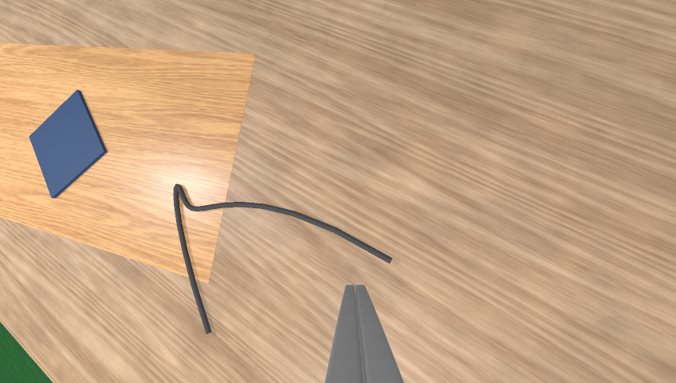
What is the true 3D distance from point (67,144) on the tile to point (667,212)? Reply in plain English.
They're about 25.8 inches apart.
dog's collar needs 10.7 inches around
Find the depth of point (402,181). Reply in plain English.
I'd estimate 11.1 inches.
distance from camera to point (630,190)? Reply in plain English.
It's about 9.1 inches away.
